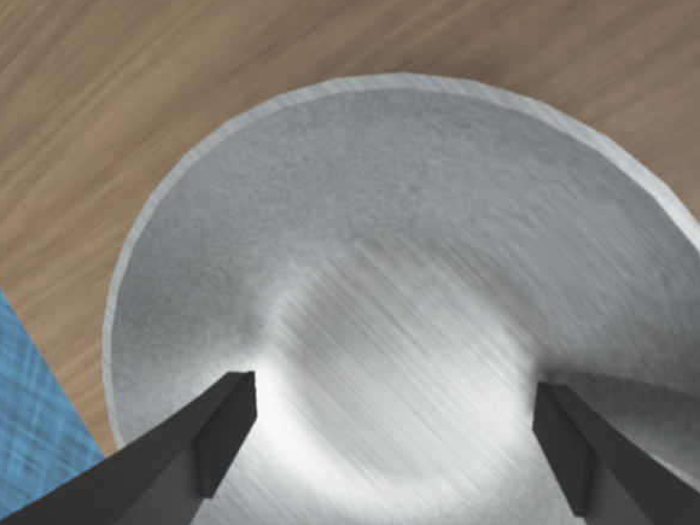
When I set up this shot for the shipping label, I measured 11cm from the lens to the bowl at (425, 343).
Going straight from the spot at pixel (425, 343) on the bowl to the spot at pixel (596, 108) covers 7cm.
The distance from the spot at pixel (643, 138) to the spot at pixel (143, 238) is 11cm.
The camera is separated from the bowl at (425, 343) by 11cm.
